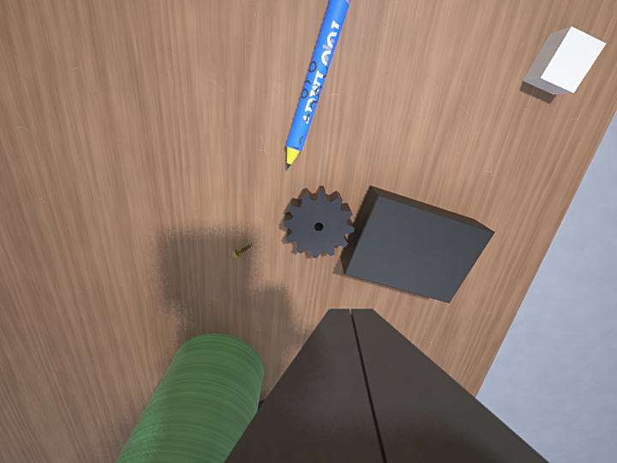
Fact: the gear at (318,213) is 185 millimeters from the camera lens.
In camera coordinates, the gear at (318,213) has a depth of 185 millimeters.
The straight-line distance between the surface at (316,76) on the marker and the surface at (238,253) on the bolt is 134 millimeters.
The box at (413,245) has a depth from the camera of 185 millimeters.
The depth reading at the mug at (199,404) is 191 millimeters.
